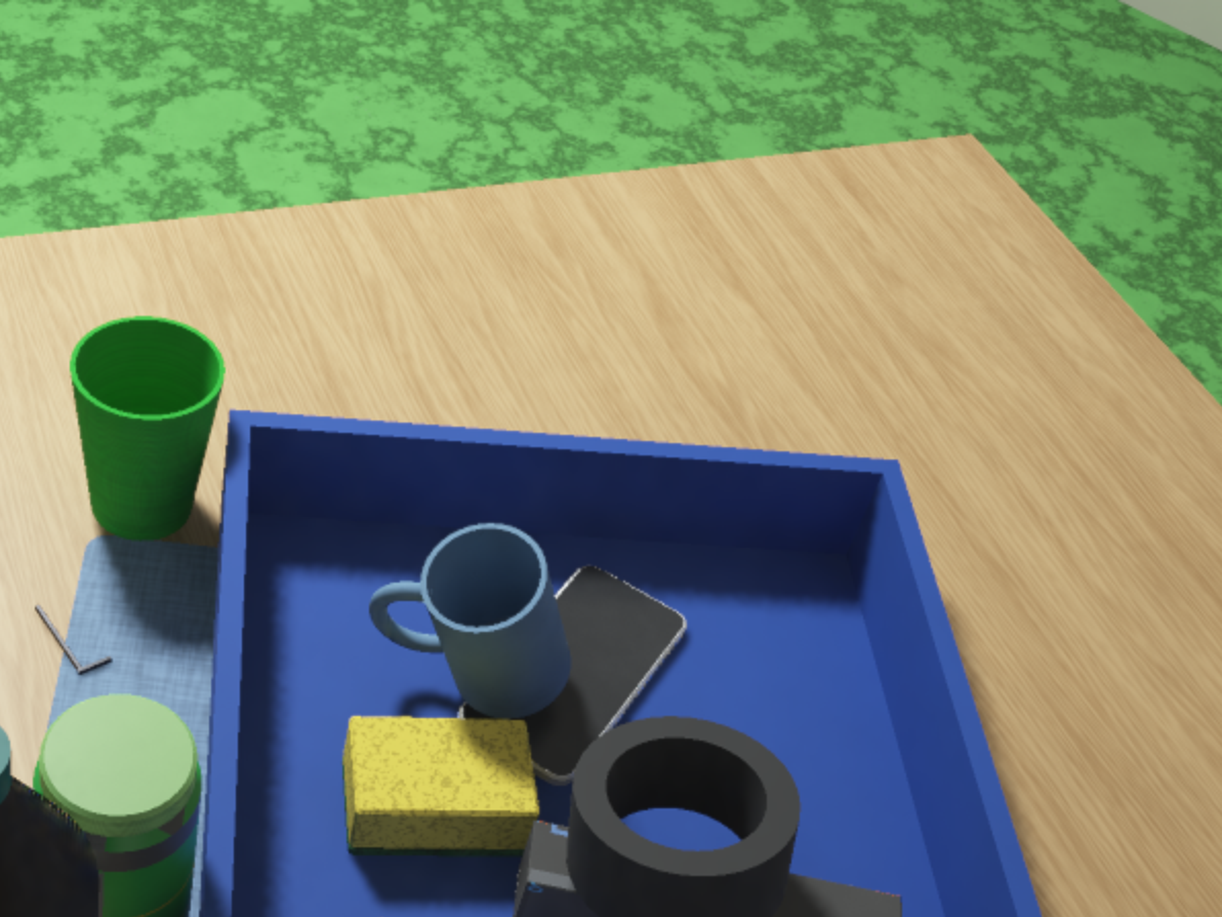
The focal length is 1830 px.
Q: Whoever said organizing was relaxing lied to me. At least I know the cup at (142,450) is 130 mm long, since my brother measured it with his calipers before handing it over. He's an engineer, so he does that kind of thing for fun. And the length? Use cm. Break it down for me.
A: True size = 13.0 cm (given)
There's nothing to calculate: the length is 13.0 cm.
